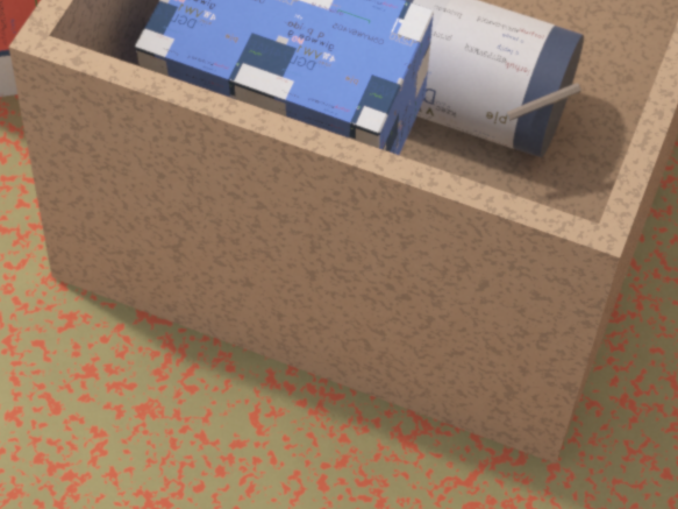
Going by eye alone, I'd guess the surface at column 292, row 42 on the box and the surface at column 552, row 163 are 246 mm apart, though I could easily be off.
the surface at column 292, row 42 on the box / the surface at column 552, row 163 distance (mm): 193
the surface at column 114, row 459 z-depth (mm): 779
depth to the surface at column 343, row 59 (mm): 740
